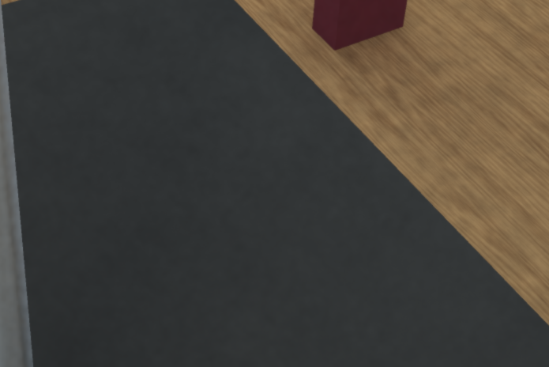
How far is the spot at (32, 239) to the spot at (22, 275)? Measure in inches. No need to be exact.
Approx. 15 in.

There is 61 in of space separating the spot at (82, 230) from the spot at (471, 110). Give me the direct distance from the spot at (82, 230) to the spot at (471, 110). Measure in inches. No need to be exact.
61 in.

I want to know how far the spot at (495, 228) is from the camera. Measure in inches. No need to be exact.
Approx. 77 in.

